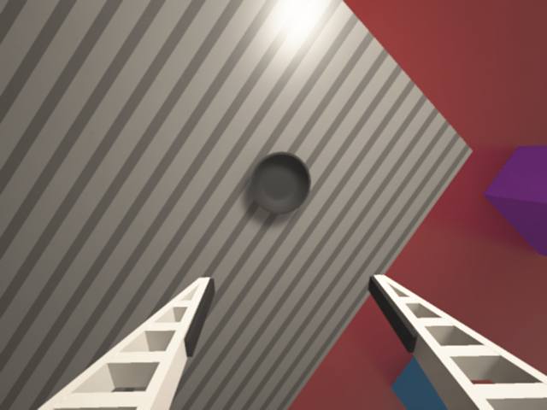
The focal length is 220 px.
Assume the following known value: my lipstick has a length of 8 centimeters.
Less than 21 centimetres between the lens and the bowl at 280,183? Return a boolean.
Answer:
False
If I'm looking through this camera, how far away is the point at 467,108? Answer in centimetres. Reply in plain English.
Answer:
Somewhere near 133.1 centimetres.
